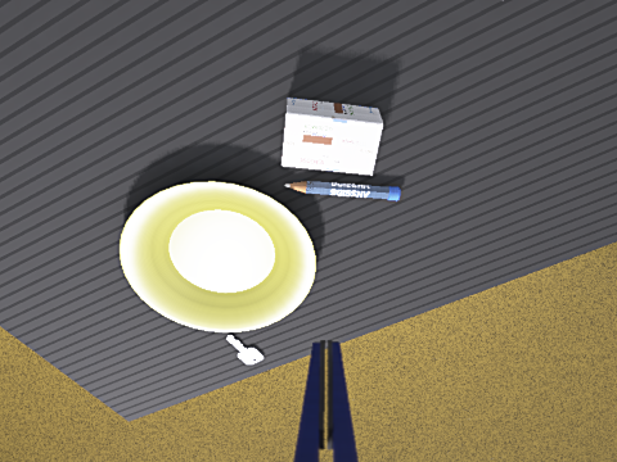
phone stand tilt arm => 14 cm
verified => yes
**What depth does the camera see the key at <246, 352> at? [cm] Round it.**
46 cm

